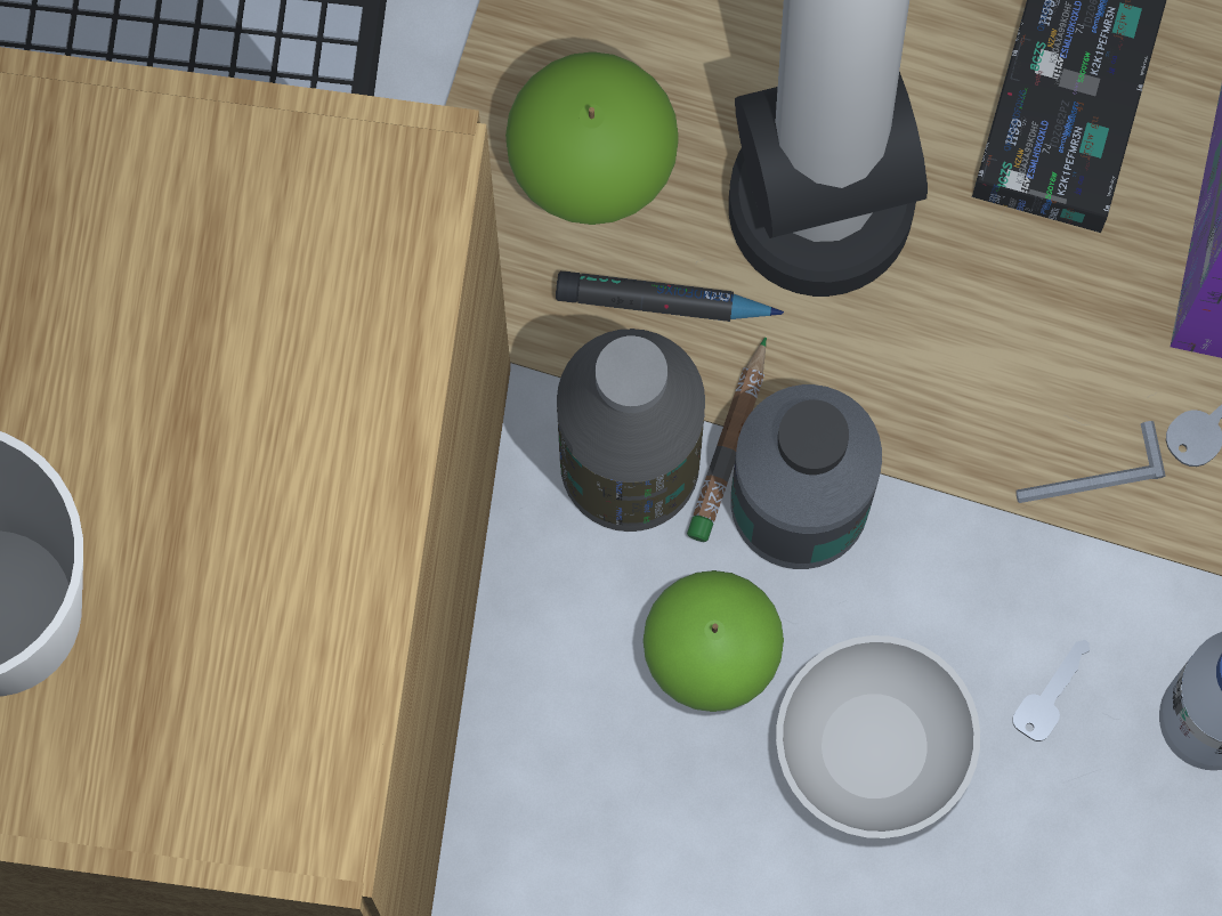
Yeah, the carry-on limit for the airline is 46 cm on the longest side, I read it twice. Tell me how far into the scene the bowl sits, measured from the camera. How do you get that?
True span: about 9.0 cm
Opposite edges: (776, 736), (979, 736)
Span in pixels = 979 - 776 = 203 px
Focal length: about 4480 px
Distance = focal length * true span / span in pixels = 4480 * 9.0 / 203 = 198.6 cm
